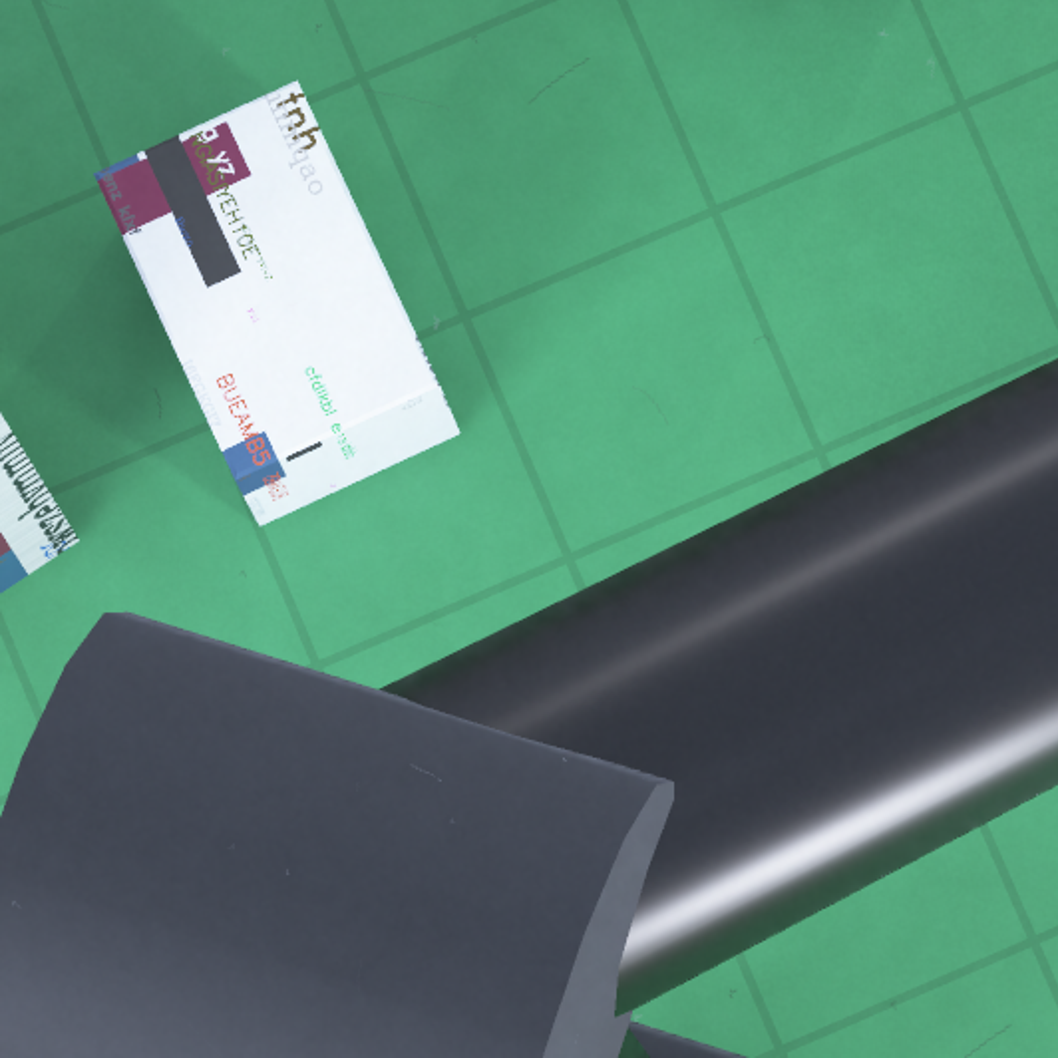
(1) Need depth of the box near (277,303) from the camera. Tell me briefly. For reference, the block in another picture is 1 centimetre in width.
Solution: The depth is 172 centimetres.
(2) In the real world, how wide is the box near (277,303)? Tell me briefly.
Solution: Something like 4 centimetres.
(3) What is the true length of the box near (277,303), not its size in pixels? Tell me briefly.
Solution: Approximately 7 centimetres.
